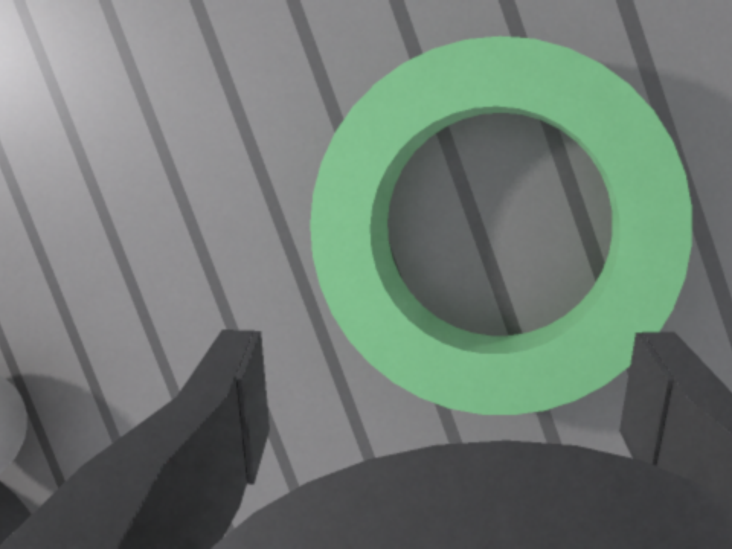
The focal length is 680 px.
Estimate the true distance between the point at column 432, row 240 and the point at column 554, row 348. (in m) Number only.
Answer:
0.057
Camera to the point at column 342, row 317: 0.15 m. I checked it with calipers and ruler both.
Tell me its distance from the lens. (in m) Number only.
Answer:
0.15
